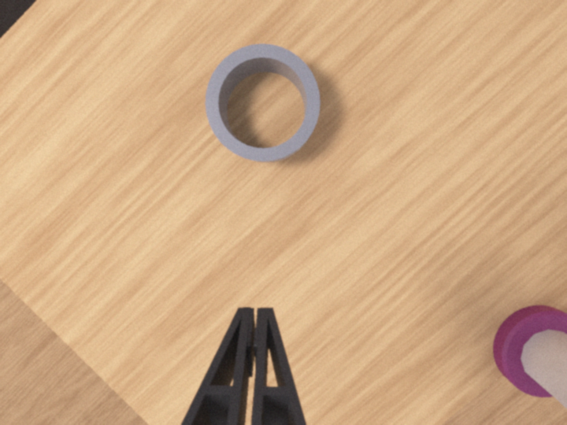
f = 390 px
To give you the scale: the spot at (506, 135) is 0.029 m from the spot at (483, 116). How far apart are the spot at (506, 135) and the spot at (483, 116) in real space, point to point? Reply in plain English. The vector from the spot at (506, 135) to the spot at (483, 116) has a length of 0.029 m.
